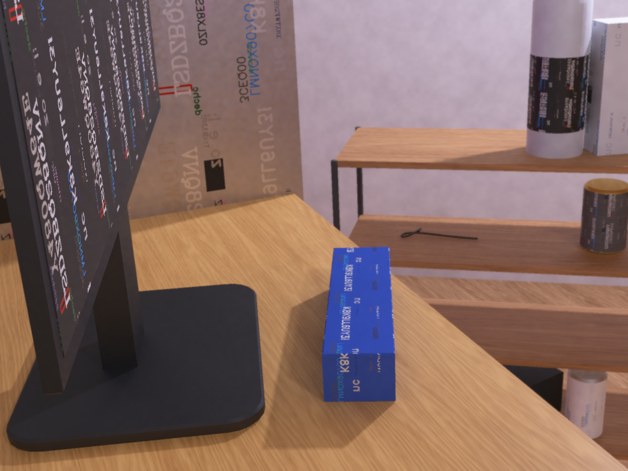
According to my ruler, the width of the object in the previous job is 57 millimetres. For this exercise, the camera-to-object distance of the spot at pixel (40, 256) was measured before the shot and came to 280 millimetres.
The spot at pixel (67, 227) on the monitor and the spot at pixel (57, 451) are 197 millimetres apart.
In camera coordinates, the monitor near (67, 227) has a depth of 323 millimetres.
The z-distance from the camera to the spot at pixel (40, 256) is 280 millimetres.
